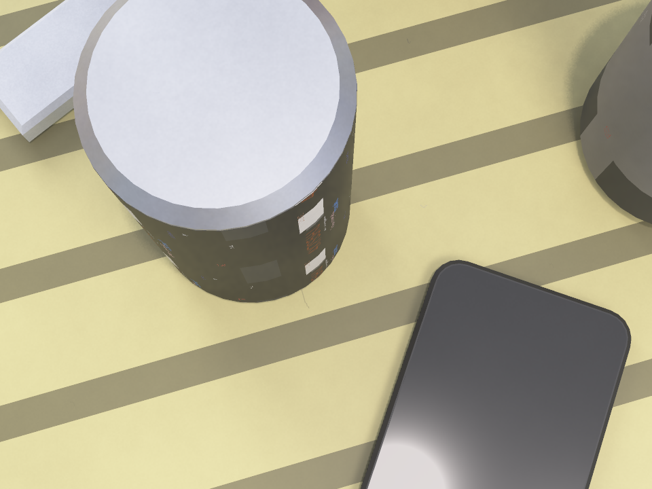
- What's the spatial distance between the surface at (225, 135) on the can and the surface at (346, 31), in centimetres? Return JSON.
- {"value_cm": 14.7}
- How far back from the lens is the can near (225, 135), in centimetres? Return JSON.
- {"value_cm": 23.1}
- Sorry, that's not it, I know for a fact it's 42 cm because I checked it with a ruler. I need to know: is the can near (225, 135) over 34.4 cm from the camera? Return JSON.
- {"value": true}
